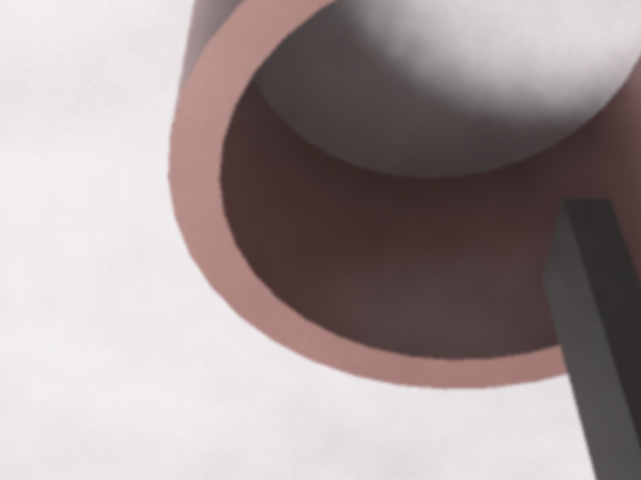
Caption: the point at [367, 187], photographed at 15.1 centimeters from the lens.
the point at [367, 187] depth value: 15.1 centimeters.
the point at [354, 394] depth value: 19 centimeters.
